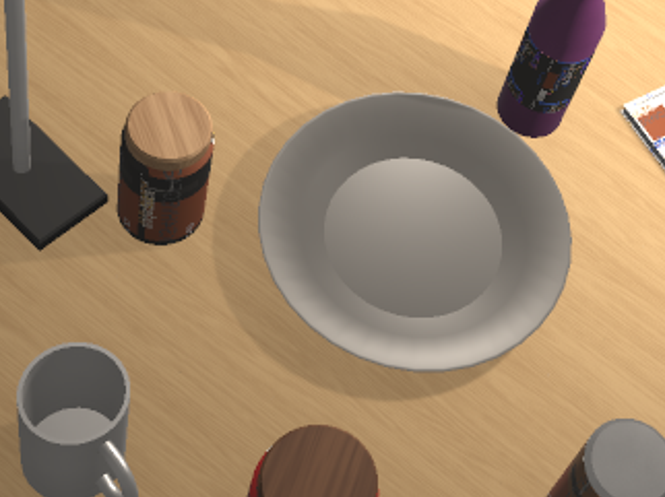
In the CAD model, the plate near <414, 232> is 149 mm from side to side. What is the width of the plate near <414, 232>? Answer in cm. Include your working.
Physical span ~ 14.9 cm (your figure)
No estimate is needed, so the answer is 14.9 cm.
